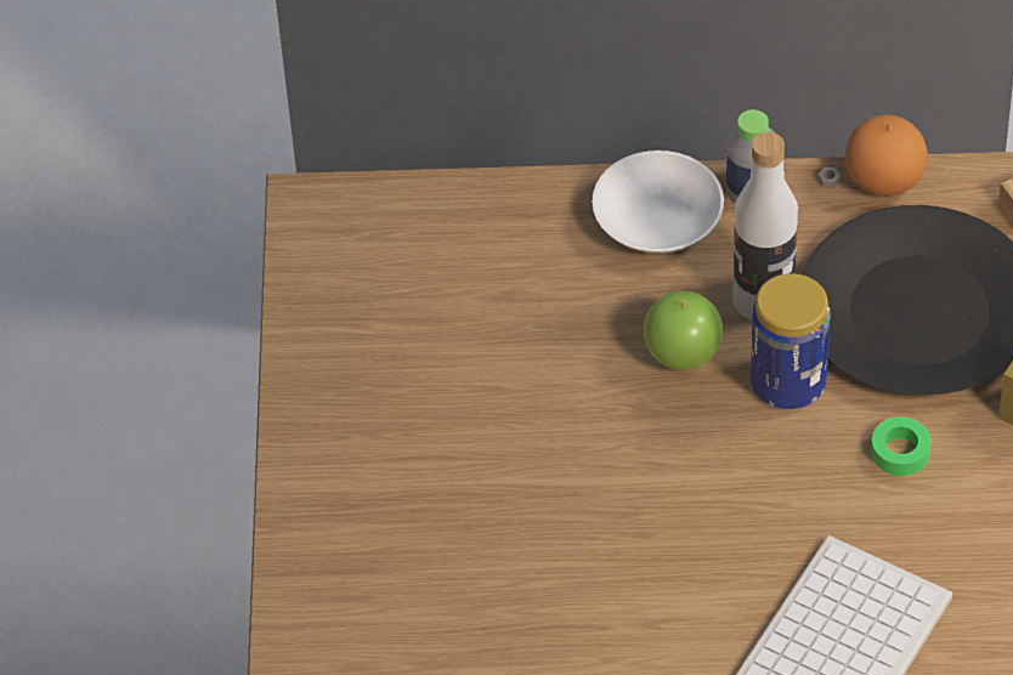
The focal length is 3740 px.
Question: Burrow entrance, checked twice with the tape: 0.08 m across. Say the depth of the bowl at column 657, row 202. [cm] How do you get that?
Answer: Physical size: about 12.9 cm
Edge pixels: (593, 202), (723, 202)
Size in pixels = 723 - 593 = 130 px
Distance = focal length * physical size / size in pixels = 3740 * 12.9 / 130 = 371.1 cm
